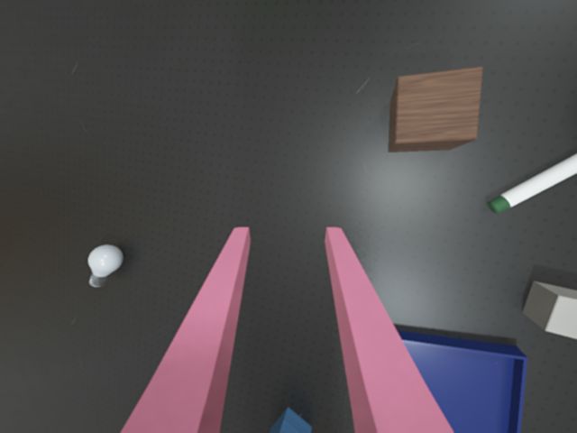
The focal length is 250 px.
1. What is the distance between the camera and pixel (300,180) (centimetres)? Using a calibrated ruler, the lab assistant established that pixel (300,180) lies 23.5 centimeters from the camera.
23.5
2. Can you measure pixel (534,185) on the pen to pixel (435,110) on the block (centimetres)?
9.7
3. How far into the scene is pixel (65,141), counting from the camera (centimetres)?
31.7
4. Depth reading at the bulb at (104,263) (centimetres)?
28.5
